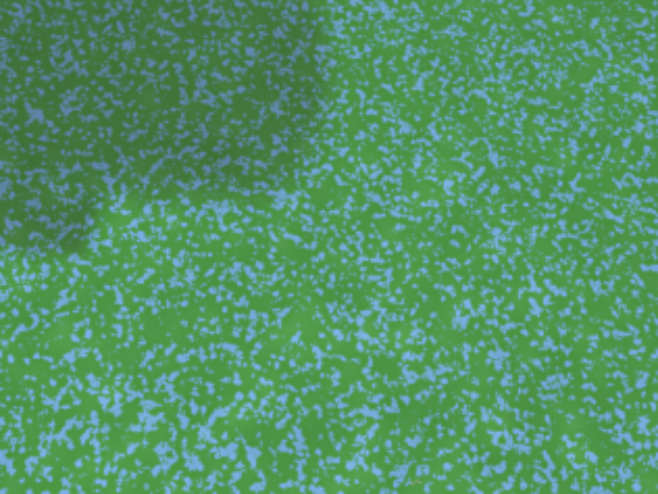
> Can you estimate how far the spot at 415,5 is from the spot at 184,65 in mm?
About 70 mm
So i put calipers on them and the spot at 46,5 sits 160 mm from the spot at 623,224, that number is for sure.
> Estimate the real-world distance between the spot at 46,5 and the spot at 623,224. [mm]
160 mm
